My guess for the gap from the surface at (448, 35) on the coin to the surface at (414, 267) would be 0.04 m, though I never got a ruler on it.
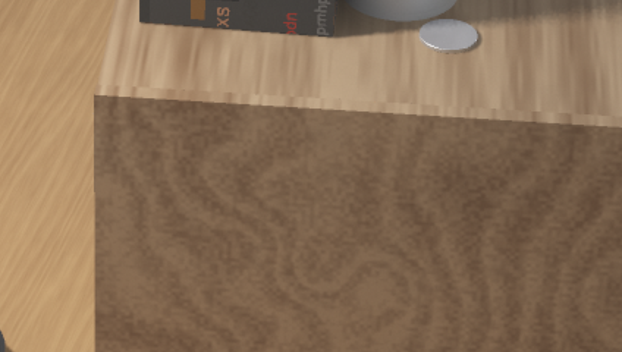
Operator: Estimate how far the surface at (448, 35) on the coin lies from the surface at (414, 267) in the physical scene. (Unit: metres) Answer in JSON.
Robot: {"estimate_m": 0.1}
